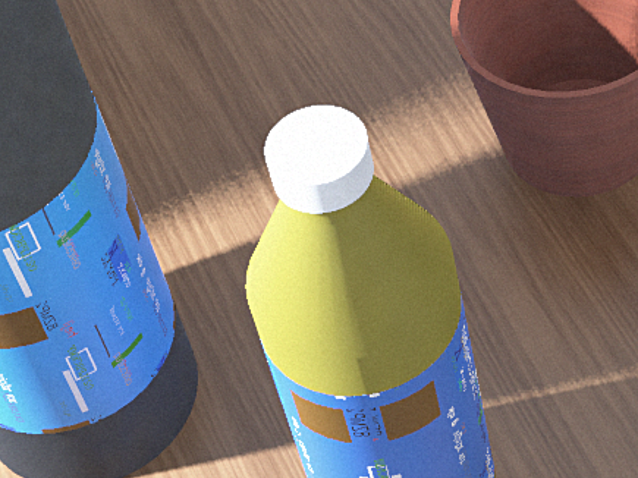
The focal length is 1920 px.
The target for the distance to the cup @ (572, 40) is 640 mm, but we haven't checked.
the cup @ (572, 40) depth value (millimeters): 807
